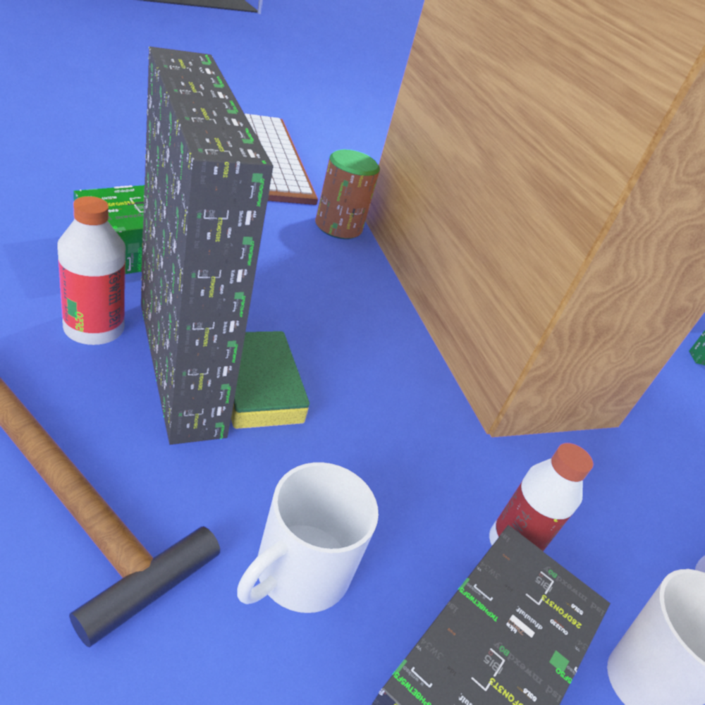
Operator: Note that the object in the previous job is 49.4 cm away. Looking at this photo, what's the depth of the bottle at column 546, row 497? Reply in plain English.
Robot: The depth of the bottle at column 546, row 497 is 51.9 cm.
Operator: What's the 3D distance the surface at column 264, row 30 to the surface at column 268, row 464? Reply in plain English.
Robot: The surface at column 264, row 30 and the surface at column 268, row 464 are 143.2 cm apart.
